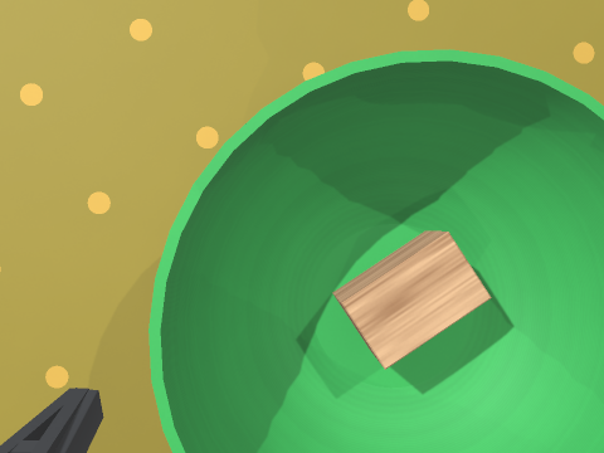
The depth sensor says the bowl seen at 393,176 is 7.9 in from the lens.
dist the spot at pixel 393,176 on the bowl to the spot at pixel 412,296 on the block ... 1.8 in.
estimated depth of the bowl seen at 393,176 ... 7.9 in.
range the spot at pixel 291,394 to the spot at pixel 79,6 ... 6.2 in.
